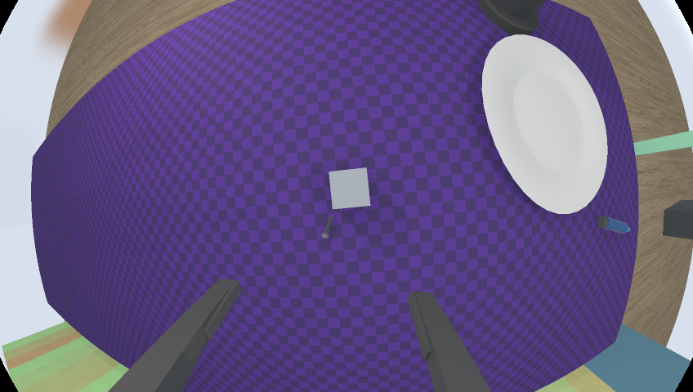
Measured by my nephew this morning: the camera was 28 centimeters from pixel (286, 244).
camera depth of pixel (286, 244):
28 centimeters.
